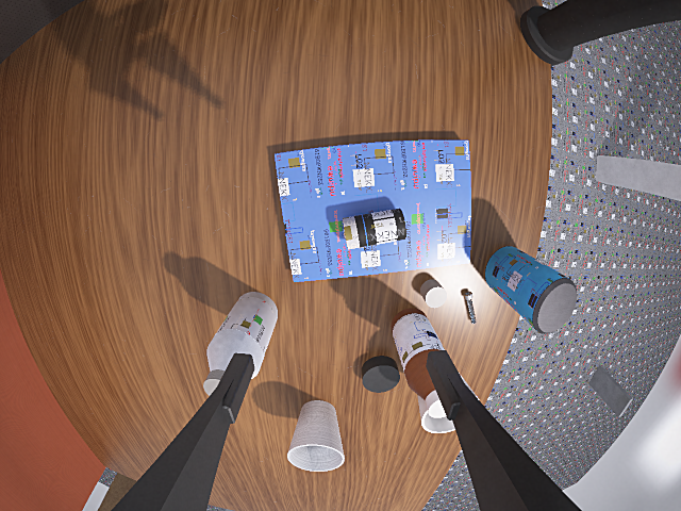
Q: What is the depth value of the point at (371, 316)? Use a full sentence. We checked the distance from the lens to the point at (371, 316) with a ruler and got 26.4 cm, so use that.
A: The scene depth at the point at (371, 316) is 26.4 cm.
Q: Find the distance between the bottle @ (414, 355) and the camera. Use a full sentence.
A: The distance between the lens and the bottle @ (414, 355) is 20.1 cm.
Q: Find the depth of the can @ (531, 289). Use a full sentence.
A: Seen from the camera, the can @ (531, 289) lies at a depth of 17.8 cm.
